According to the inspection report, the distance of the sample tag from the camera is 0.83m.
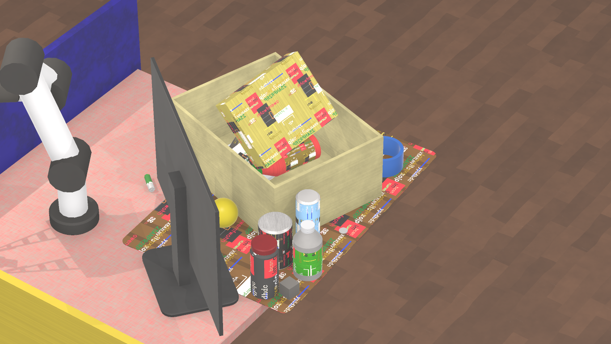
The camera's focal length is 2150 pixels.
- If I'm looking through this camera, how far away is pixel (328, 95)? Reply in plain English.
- Pixel (328, 95) is at a depth of 4.86m.
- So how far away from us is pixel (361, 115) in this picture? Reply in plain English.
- Relative to the camera, pixel (361, 115) sits at a depth of 6.09m.
